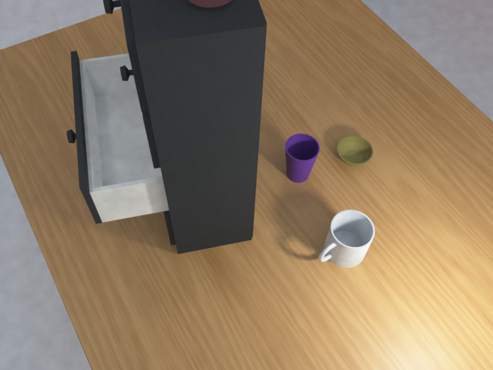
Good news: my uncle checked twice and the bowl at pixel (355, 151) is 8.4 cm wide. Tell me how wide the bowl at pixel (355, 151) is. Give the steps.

True span = 8.4 cm (as stated)
So the width is 8.4 cm.
